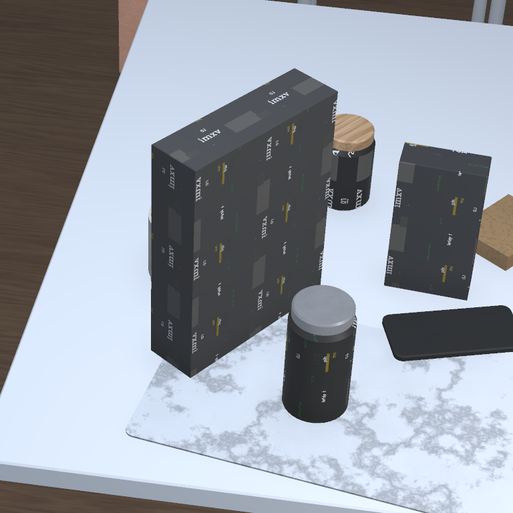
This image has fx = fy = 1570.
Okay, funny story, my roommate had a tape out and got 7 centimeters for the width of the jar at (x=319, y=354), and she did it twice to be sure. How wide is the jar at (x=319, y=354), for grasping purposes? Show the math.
Physical size ≈ 7.0 cm (your figure)
So the width is 7.0 cm.
